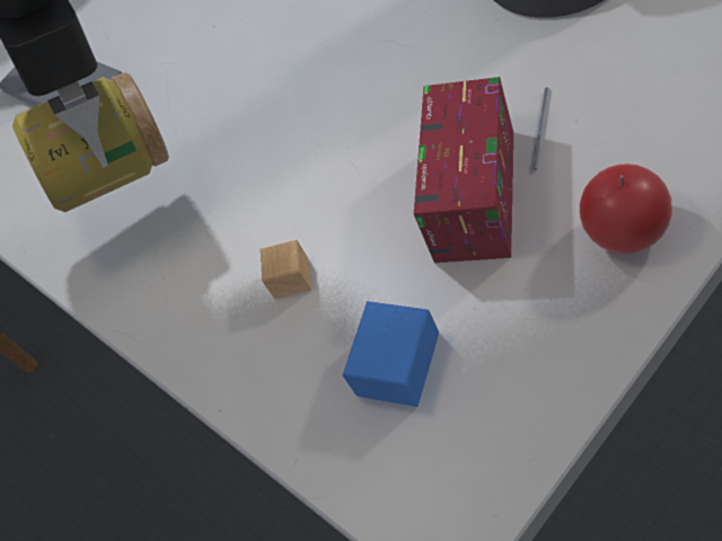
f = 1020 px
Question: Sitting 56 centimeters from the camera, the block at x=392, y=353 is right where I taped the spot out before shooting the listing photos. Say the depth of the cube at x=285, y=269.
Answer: approx. 61.7 centimeters

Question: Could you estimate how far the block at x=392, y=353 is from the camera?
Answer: 56 centimeters

